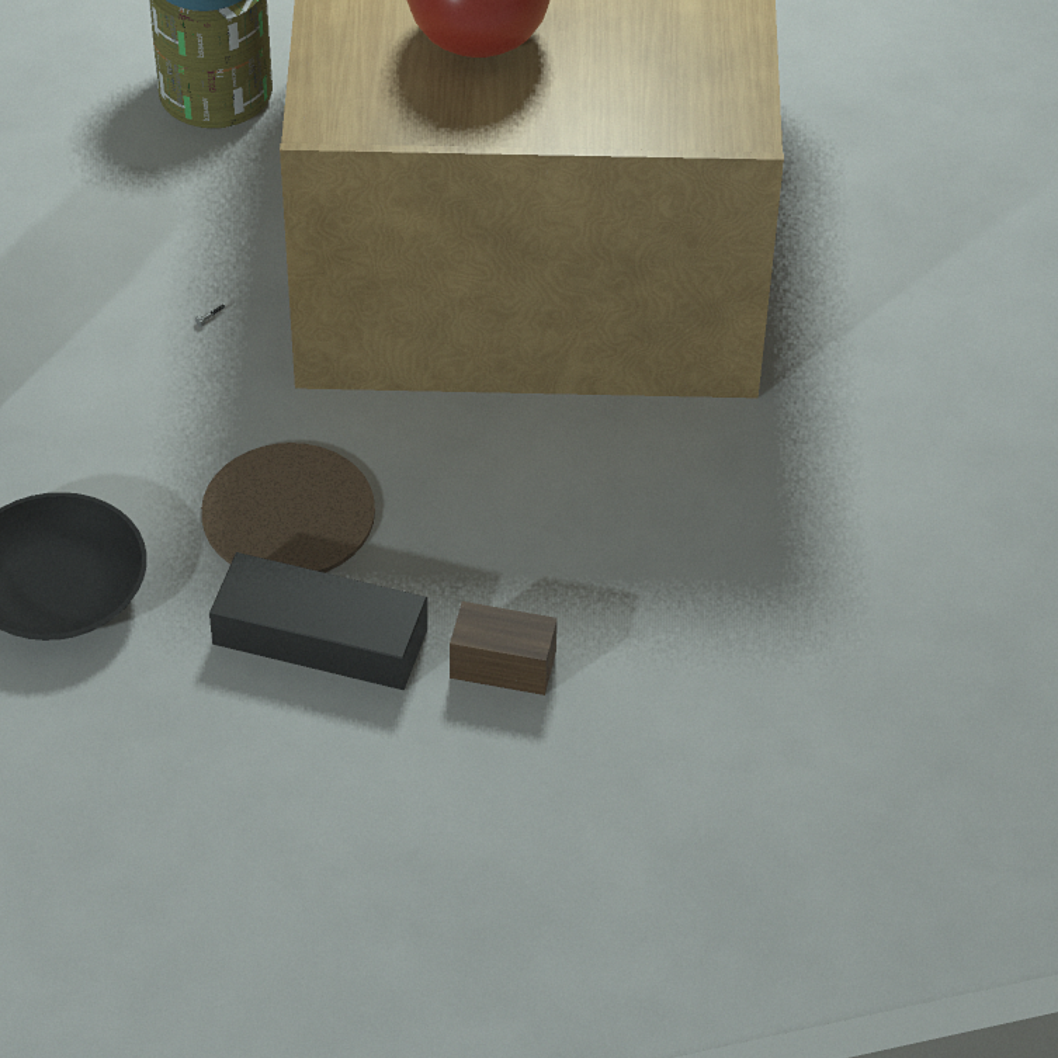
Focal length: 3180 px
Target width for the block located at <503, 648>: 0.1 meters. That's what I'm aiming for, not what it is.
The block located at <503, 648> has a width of 0.06 meters.
